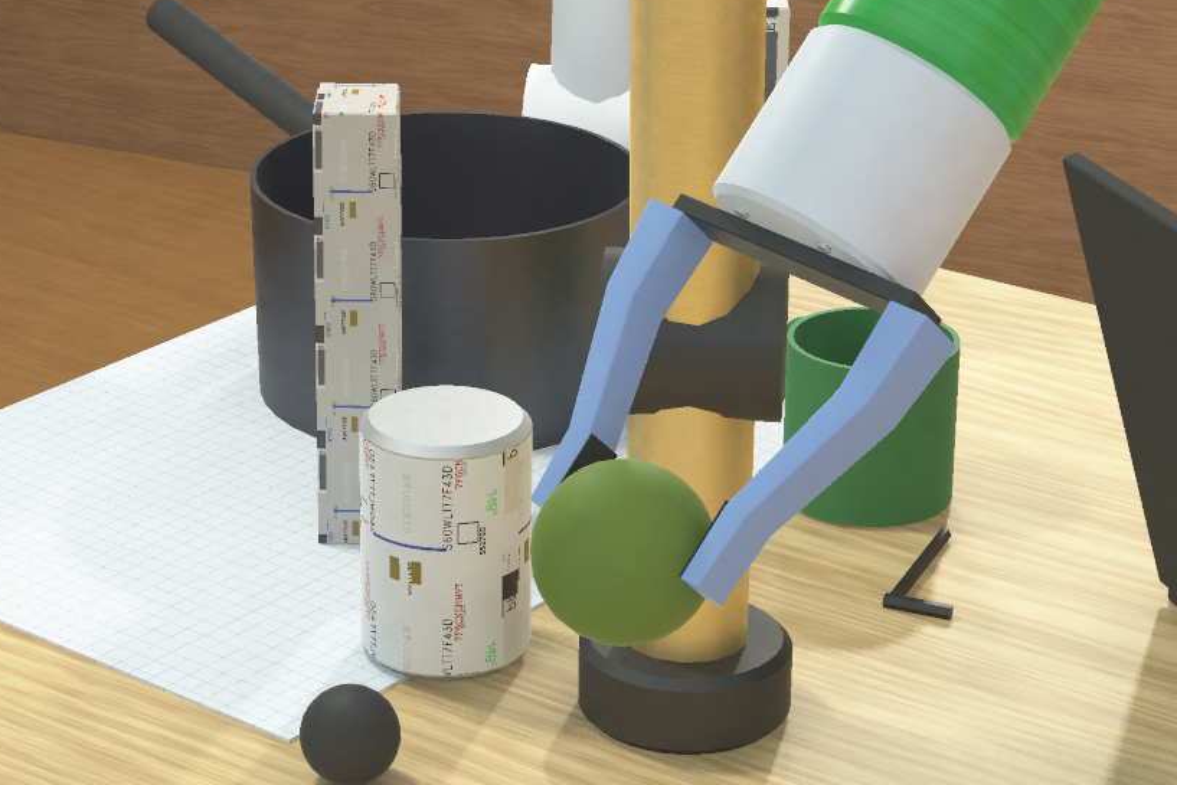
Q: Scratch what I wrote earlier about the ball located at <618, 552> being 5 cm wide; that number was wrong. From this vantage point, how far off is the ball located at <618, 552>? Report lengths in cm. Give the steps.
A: Actual size ≈ 4.9 cm
Opposite edges: (530, 544), (689, 558)
Size in the image = √((689 - 530)² + (558 - 544)²) = 160 px
Focal length ≈ 3540 px
Distance from the camera = focal length · actual size / size in the image = 3540 · 4.9 / 160 = 108.4 cm
